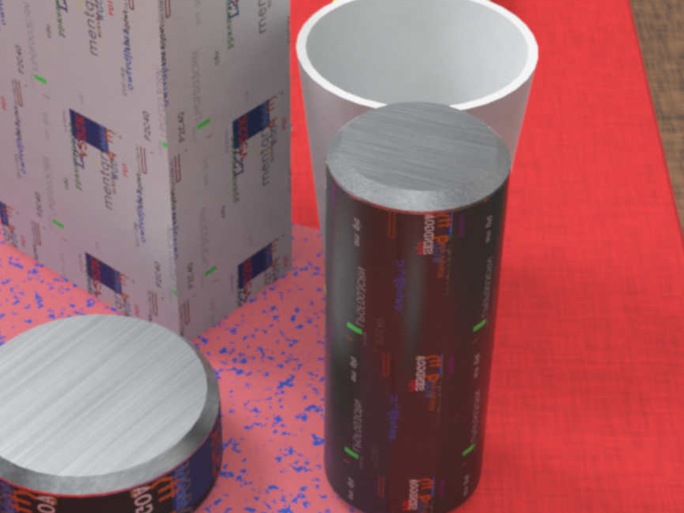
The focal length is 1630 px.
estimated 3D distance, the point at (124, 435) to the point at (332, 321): 7.7 centimetres.
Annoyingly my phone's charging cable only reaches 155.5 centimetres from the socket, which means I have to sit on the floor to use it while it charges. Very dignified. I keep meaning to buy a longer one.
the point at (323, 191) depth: 56.9 centimetres.
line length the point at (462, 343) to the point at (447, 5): 15 centimetres.
